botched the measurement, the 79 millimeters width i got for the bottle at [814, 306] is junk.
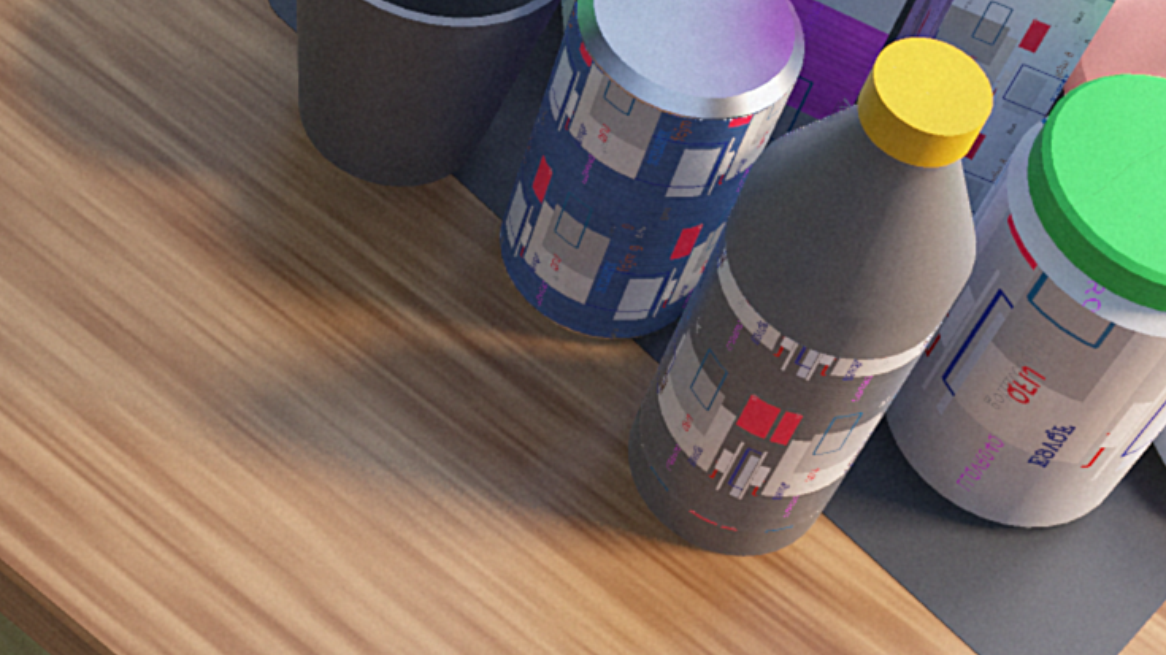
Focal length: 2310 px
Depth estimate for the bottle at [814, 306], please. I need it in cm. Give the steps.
Physical span ~ 6.1 cm
Endpoints: (720, 232), (919, 354)
Span in pixels = sqrt((919 - 720)**2 + (354 - 232)**2) = 233 px
Distance from the camera = focal length * physical span / span in pixels = 2310 * 6.1 / 233 = 60.5 cm
